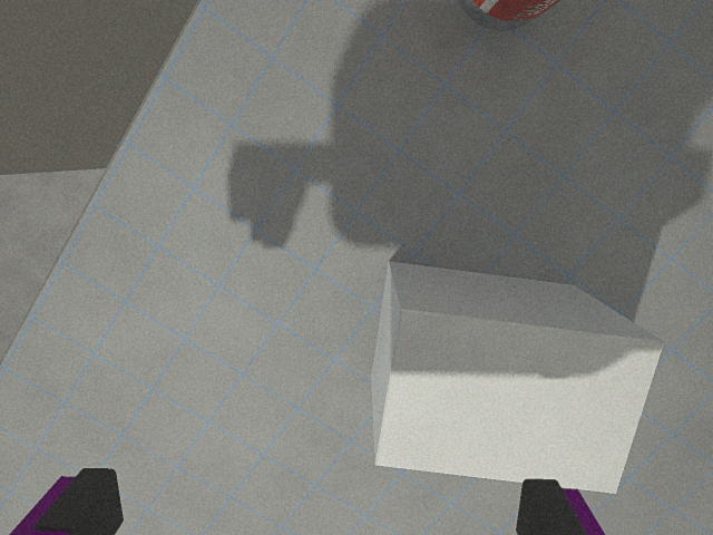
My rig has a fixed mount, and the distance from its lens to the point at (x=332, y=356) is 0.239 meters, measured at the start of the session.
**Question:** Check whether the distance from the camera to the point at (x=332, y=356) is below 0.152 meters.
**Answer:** No.

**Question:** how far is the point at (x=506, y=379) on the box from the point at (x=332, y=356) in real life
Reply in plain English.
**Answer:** 0.101 meters

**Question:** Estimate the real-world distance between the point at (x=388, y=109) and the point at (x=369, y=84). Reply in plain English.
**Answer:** It comes to 0.014 meters.

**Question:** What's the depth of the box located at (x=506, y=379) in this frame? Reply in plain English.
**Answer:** Depth: 0.163 meters.

